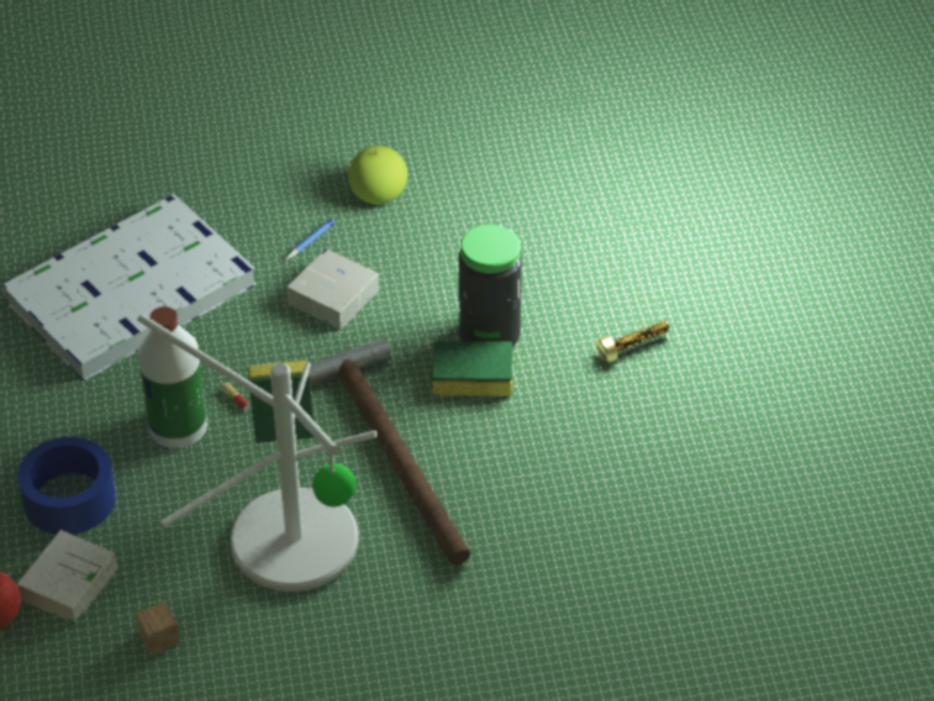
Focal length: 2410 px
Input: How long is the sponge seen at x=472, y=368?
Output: About 0.09 metres
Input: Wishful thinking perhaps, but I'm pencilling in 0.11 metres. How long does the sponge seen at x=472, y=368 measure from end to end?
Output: About 0.09 metres
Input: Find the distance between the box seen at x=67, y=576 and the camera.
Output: About 2.56 metres
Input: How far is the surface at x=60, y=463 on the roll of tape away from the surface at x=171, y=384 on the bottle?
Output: About 0.16 metres
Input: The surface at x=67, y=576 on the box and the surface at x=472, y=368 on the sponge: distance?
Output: About 0.52 metres
